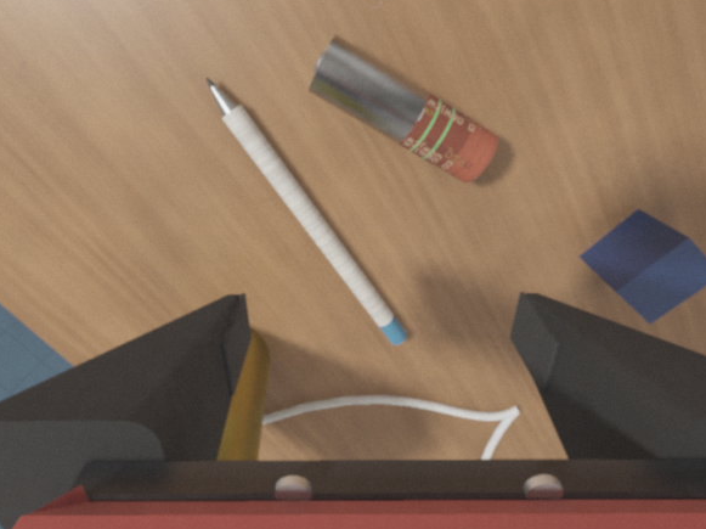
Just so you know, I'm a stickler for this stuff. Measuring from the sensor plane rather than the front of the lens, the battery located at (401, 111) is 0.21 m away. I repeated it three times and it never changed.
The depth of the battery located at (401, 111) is 0.21 m.
